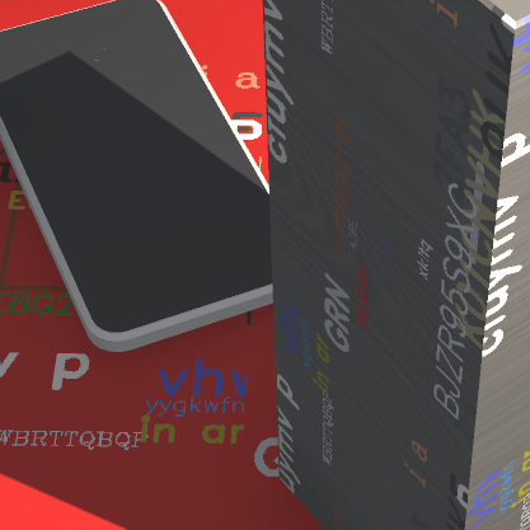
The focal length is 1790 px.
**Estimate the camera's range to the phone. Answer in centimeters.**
56.7cm

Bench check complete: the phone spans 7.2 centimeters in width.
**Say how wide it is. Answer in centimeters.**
7.2cm

